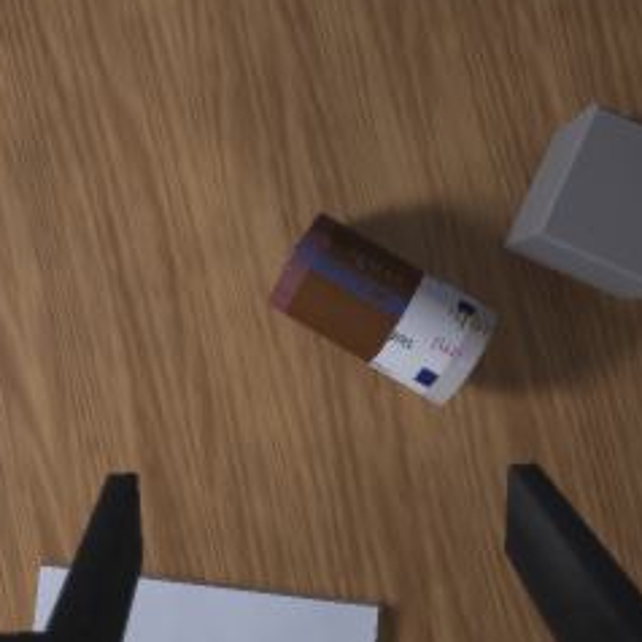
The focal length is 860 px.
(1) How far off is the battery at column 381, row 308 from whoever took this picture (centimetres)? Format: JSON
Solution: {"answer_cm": 24.8}
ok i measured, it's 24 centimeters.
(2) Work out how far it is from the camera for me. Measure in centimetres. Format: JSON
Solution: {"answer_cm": 24}
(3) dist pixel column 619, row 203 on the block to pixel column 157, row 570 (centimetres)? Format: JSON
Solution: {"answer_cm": 17.5}
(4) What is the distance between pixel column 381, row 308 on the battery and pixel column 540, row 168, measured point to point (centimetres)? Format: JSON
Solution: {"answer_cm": 7.3}
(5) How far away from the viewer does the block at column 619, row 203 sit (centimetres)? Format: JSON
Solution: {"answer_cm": 23.4}
